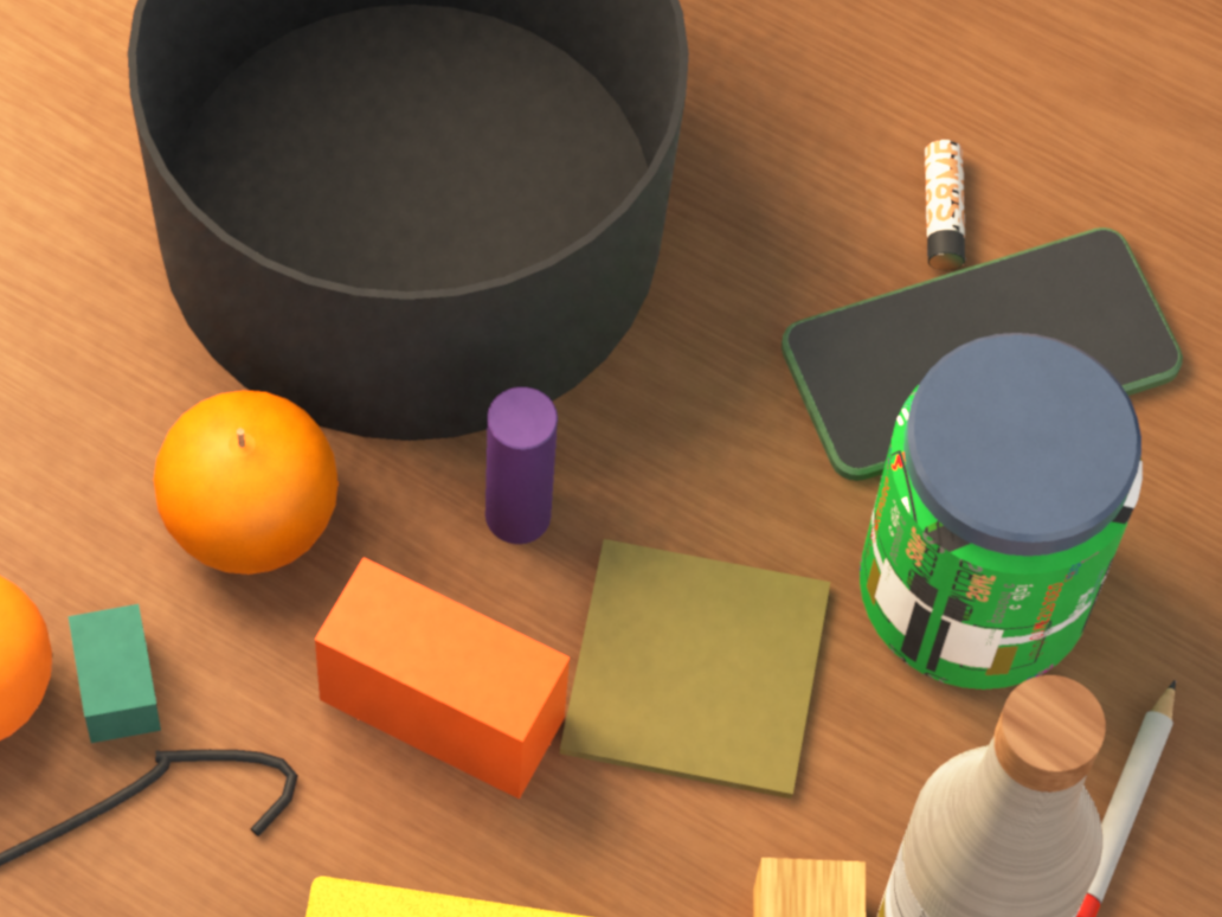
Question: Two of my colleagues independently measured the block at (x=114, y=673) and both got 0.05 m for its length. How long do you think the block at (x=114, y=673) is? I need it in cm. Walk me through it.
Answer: Physical size = 5.0 cm (given)
Answer: 5.0 cm
